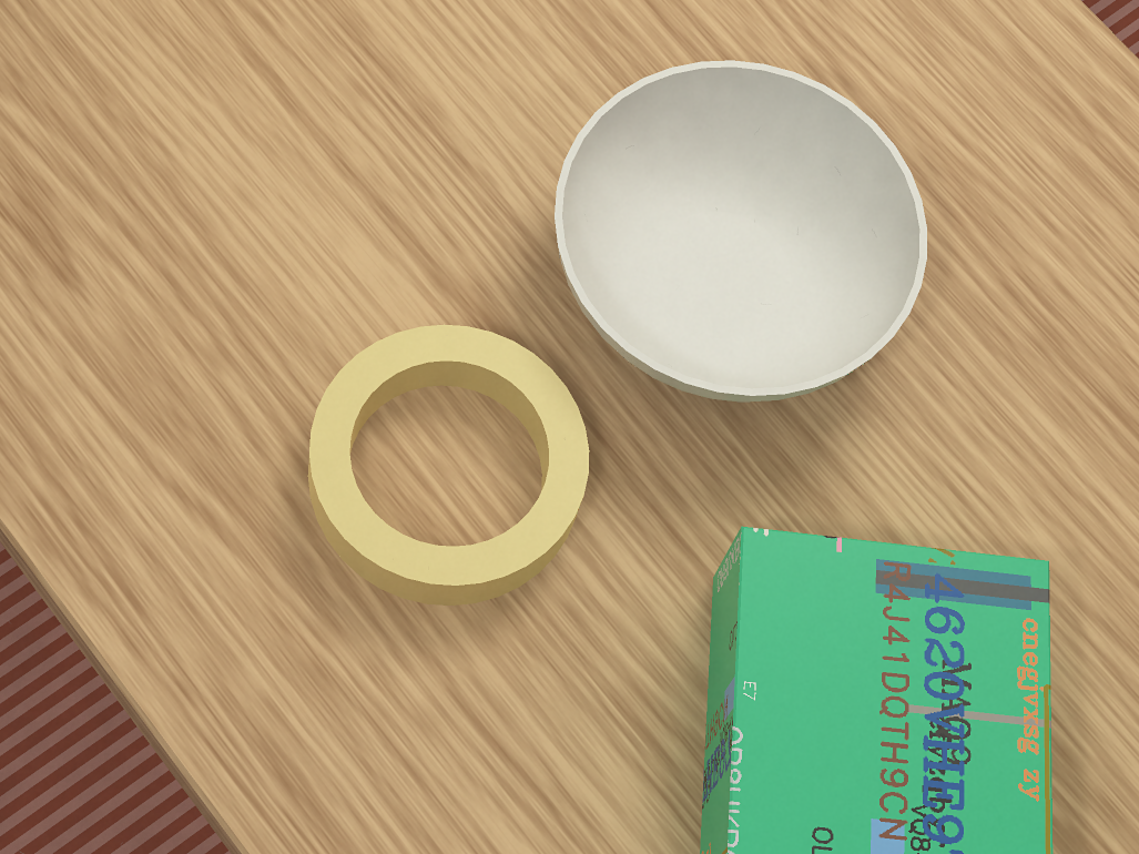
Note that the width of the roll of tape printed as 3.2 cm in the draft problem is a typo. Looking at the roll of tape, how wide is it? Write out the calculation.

Distance from the camera ≈ 88.3 cm
Opposite edges: (308, 465), (588, 465)
Span in pixels = 588 − 308 = 280 px
Focal length ≈ 2330 px
Real span = distance from the camera × span in pixels ÷ focal length = 88.3 × 280 ÷ 2330 = 10.6 cm
